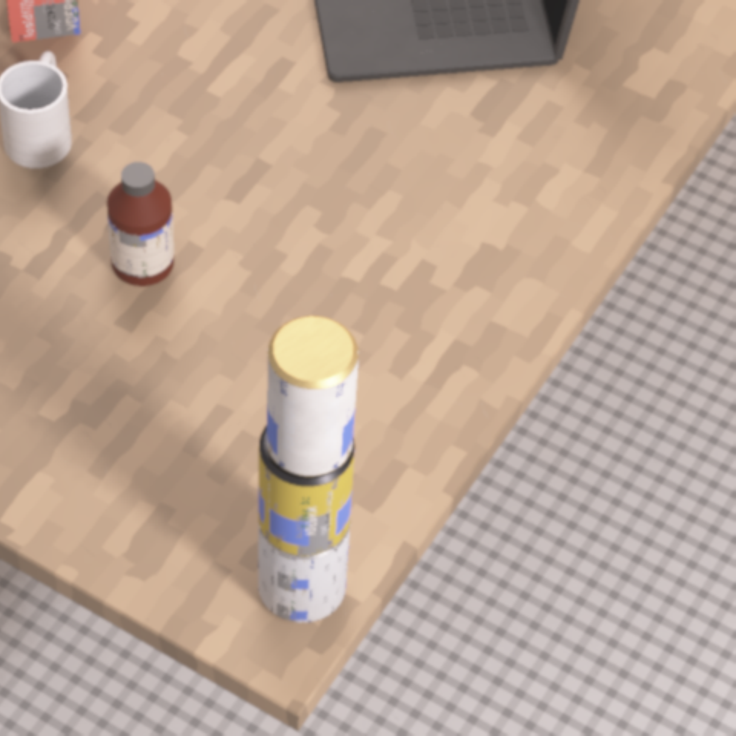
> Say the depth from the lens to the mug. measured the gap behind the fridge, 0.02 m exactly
2.19 m
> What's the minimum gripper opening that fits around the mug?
0.06 m
